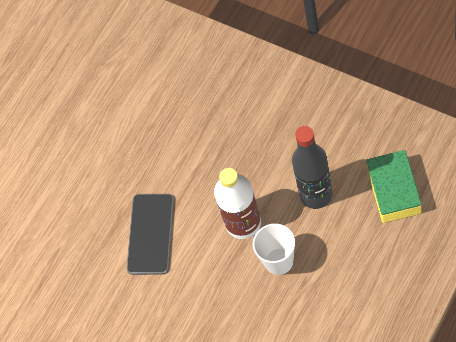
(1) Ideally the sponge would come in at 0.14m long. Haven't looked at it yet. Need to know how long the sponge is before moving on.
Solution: ~0.12m
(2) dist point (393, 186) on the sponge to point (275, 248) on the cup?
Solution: ~0.23m
